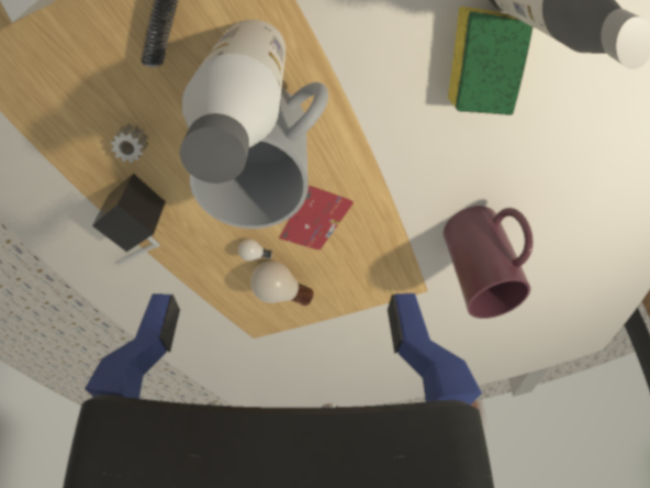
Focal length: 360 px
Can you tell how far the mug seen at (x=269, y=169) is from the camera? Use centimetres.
Approximately 32.8 cm.
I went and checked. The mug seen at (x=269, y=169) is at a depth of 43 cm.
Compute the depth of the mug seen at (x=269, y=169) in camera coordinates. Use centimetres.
The stated value is 43 cm.
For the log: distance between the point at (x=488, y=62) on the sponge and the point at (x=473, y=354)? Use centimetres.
Straight line: 82.4 cm.
